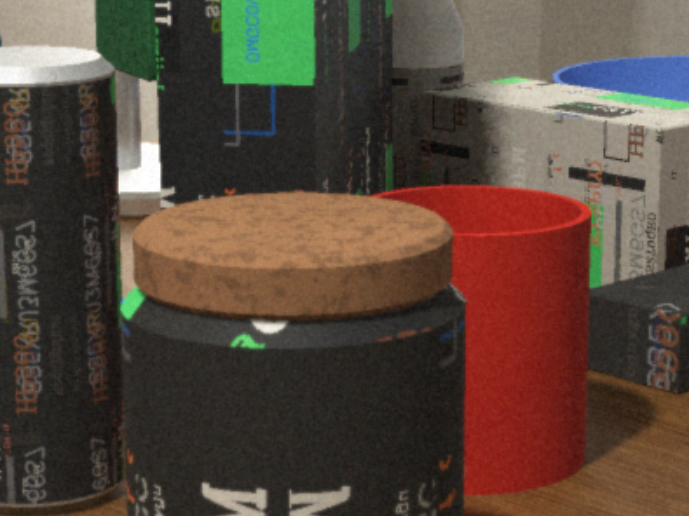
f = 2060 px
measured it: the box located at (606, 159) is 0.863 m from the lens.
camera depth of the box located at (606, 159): 0.863 m
